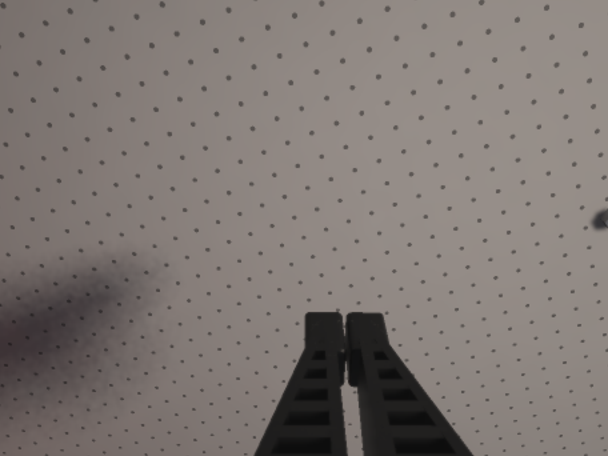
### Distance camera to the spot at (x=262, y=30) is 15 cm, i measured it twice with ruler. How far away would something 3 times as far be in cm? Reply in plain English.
It works out to 45 cm.

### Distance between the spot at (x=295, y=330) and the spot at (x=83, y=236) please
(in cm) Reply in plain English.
Straight line: 8.7 cm.

